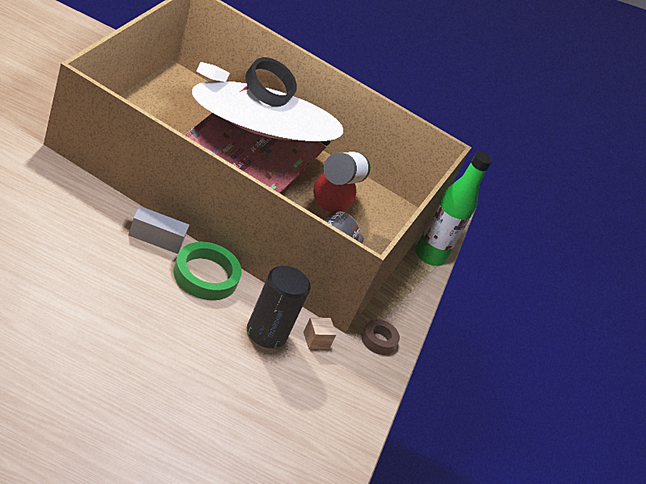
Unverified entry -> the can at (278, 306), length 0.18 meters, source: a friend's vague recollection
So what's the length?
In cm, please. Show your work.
Distance ≈ 169.2 cm
Edges: (261, 346), (295, 268)
Apparent size = √((295 - 261)² + (346 - 268)²) = 85 px
Focal length ≈ 1120 px
Real size = distance × apparent size / focal length = 169.2 × 85 / 1120 = 12.8 cm
